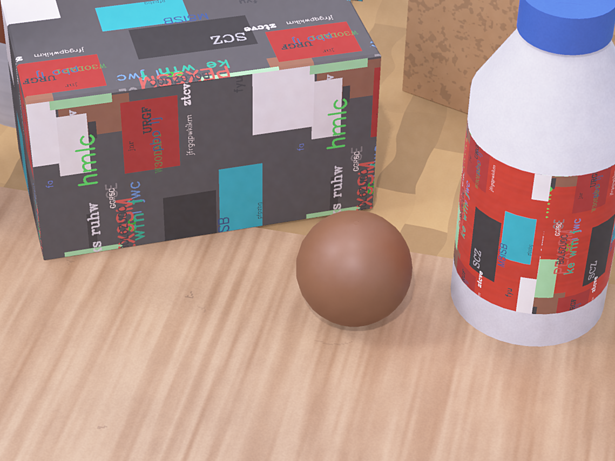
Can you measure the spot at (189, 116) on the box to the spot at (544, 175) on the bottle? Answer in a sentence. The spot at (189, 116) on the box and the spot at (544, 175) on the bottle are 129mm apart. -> The direct distance between the spot at (189, 116) on the box and the spot at (544, 175) on the bottle works out to 129mm.
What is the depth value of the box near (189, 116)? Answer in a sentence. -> Relative to the camera, the box near (189, 116) sits at a depth of 555mm.
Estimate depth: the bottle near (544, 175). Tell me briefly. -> The bottle near (544, 175) sits 502mm from the camera.
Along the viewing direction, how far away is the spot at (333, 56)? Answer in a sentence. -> The distance from the camera to the spot at (333, 56) is 558mm.
